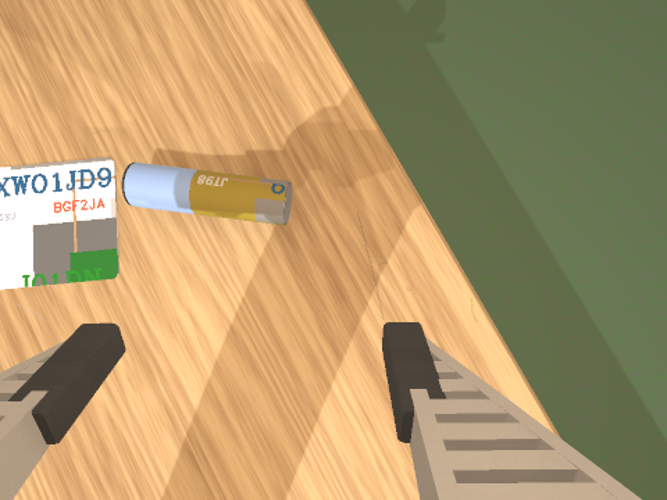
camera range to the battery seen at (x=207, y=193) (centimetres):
14.7
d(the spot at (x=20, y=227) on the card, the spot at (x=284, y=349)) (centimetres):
12.7
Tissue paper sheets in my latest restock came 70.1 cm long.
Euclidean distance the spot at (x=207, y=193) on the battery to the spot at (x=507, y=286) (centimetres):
75.4
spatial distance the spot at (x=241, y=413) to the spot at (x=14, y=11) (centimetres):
21
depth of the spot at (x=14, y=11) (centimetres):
17.6
